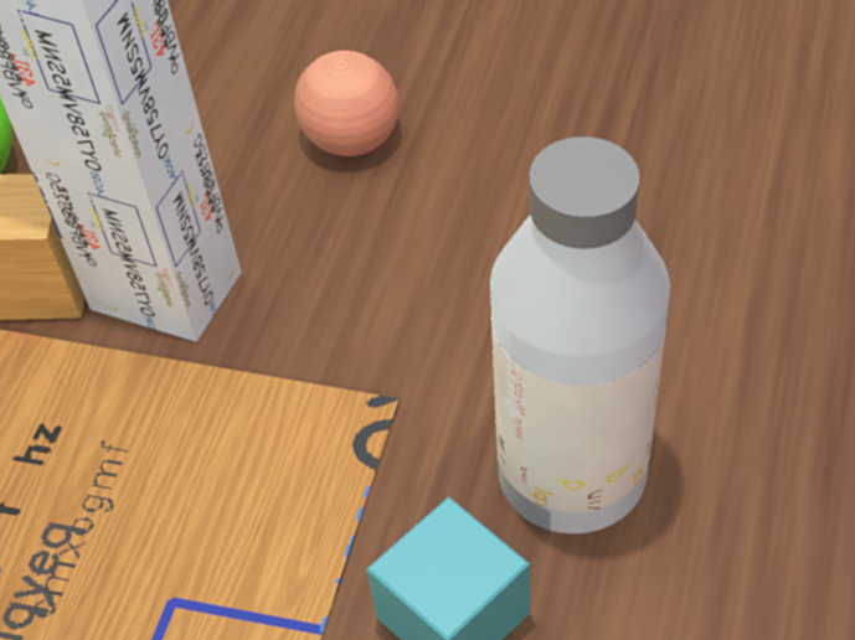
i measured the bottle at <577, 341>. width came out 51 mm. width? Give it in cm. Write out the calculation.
Actual span = 5.1 cm (as stated)
Answer: 5.1 cm
